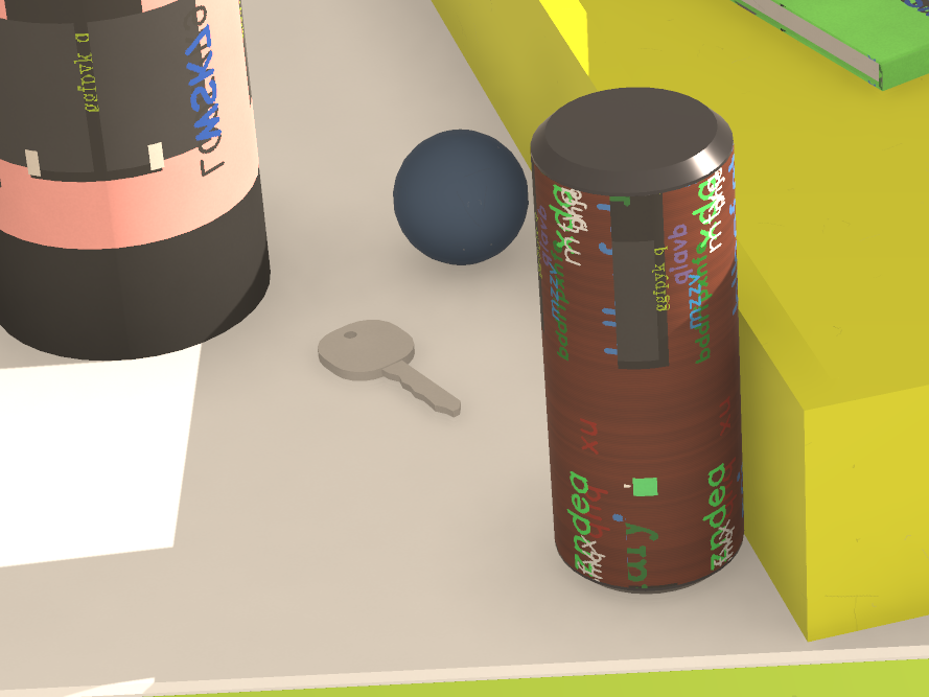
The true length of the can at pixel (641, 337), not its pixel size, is 14 centimeters.
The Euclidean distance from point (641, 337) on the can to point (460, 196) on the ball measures 18.7 centimeters.
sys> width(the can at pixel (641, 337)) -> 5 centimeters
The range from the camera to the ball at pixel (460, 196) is 104.6 centimeters.
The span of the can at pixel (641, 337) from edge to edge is 5 centimeters.
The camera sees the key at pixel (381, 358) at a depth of 102.4 centimeters.
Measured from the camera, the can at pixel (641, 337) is 88.1 centimeters away.
